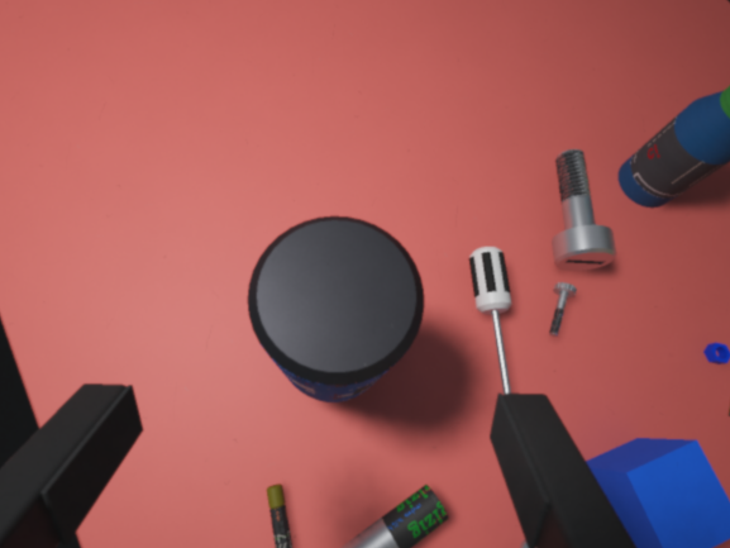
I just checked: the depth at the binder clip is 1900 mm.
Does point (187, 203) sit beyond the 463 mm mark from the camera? No
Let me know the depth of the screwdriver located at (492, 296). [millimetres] Around 267 mm
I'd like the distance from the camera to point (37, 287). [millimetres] Around 268 mm
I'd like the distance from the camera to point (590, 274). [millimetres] Around 304 mm
